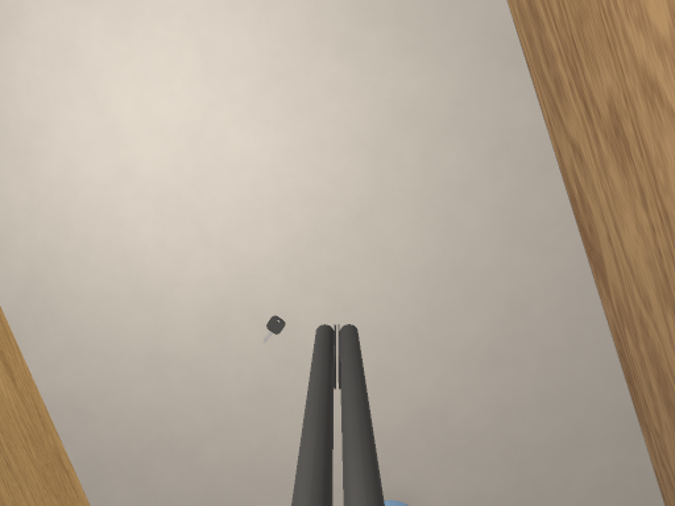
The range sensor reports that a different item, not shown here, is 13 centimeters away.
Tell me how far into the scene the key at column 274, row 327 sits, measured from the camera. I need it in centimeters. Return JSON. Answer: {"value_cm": 43.3}
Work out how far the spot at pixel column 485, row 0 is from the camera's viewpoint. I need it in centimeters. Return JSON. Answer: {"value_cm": 38.5}
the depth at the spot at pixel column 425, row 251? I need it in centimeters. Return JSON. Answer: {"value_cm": 41.6}
